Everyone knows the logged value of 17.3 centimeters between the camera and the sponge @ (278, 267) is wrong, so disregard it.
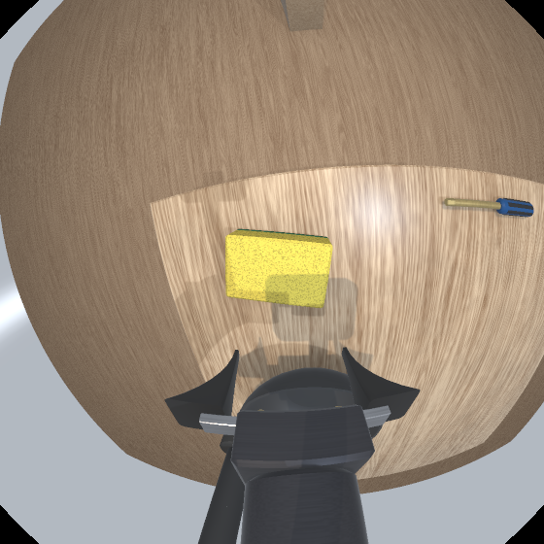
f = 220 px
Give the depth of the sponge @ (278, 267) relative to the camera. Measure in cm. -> 17.8 centimeters
